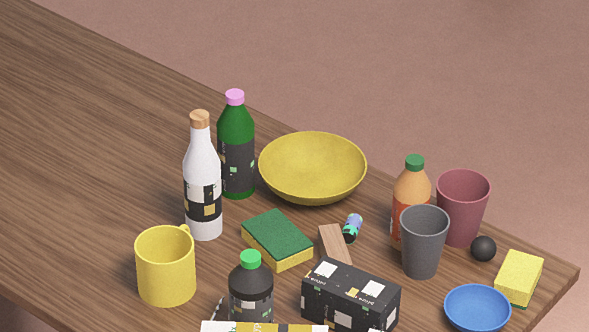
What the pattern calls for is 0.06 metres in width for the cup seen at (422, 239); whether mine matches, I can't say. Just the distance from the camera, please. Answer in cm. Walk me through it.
Real size: about 6.7 cm
Endpoints: (401, 241), (444, 241)
Size in the image = 444 - 401 = 43 px
Focal length: about 1270 px
Depth = focal length * real size / size in the image = 1270 * 6.7 / 43 = 197.9 cm
